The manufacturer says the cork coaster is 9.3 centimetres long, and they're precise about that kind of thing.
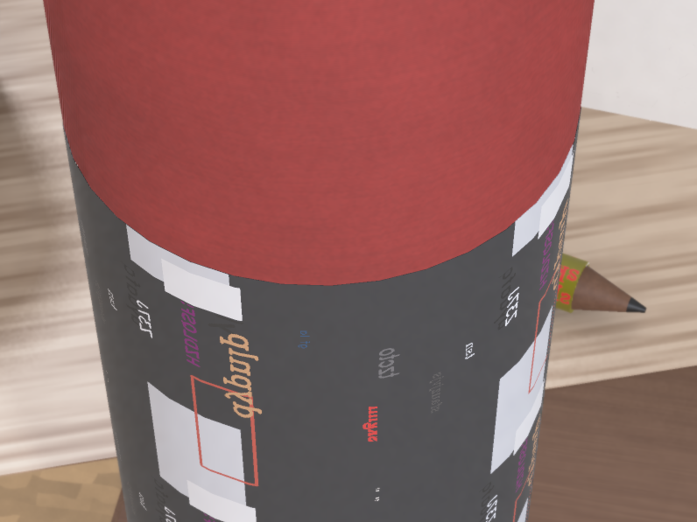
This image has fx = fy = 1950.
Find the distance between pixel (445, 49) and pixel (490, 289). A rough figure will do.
5 centimetres.
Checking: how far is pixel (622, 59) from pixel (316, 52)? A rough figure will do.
25 centimetres.
